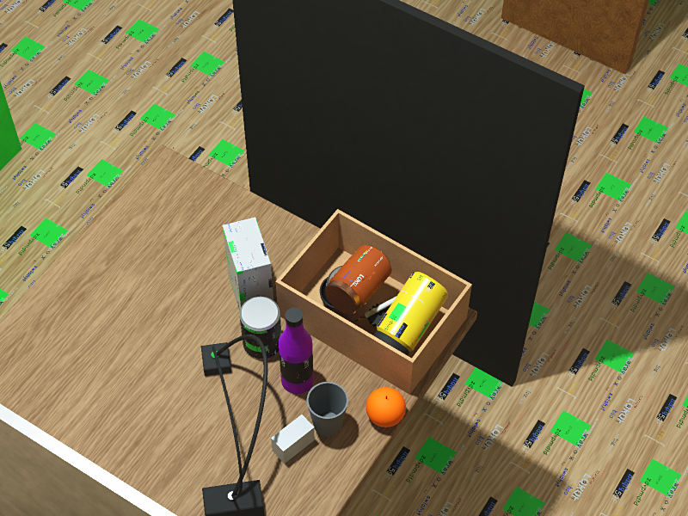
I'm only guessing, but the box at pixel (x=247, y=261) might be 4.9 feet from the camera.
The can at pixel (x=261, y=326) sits 7.8 feet from the camera.
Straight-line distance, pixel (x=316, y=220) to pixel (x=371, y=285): 2.8 feet.
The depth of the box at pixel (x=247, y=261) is 7.8 feet.
